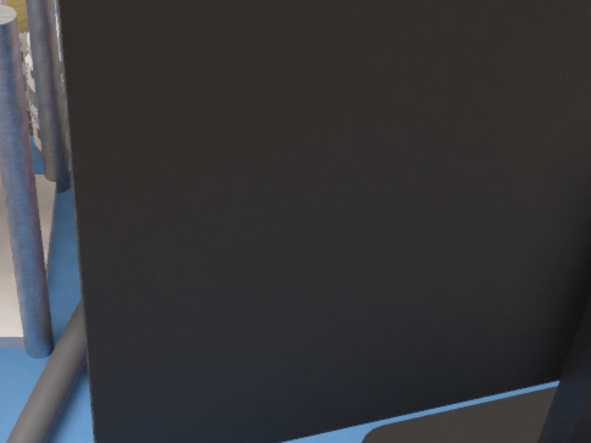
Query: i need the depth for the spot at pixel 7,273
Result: Around 34 inches.
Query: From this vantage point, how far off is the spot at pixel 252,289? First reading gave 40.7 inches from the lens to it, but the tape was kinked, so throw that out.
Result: Around 20.2 inches.
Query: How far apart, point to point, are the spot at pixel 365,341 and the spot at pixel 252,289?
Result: Around 3.3 inches.
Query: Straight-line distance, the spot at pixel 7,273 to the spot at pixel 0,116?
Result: Around 8.9 inches.
